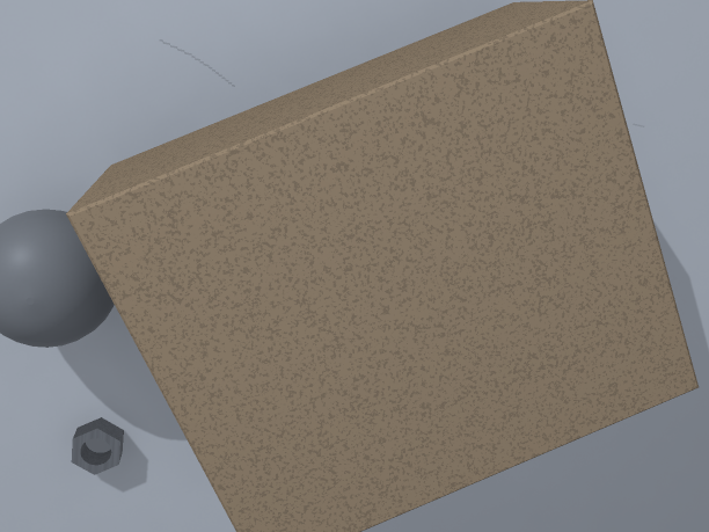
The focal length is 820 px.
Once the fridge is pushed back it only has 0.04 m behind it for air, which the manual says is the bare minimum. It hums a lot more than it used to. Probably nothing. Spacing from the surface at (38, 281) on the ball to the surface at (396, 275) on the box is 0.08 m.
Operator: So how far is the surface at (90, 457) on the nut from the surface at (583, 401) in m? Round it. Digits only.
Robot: 0.14
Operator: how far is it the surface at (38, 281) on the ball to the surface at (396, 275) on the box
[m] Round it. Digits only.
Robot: 0.08
